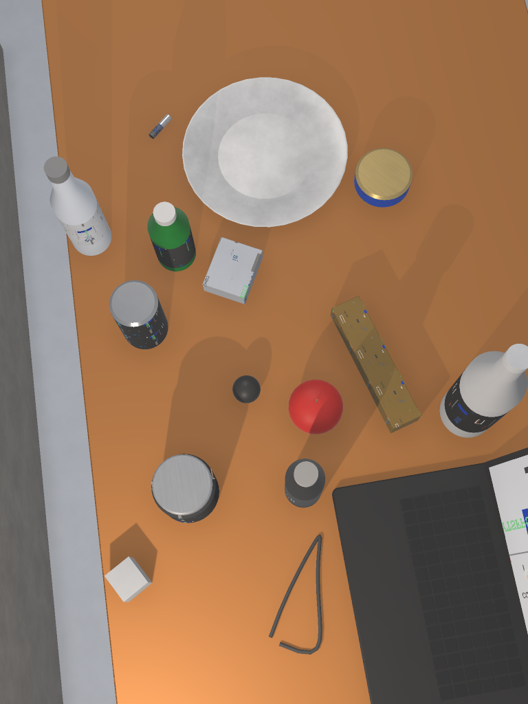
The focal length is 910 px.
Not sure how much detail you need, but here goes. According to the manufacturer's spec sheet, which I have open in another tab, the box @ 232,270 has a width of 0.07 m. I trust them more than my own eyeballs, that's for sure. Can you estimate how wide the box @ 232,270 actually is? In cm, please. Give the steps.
True size = 7.0 cm, as given
There's nothing to calculate: the width is 7.0 cm.
